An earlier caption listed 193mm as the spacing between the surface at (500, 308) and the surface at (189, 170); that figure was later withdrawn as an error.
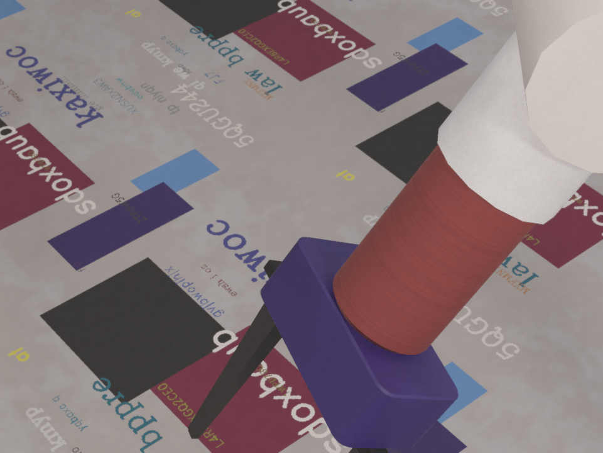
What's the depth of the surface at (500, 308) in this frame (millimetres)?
The depth is 1014mm.
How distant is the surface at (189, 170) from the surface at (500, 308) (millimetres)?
About 296mm.
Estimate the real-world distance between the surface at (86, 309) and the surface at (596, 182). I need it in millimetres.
Somewhere around 438mm.
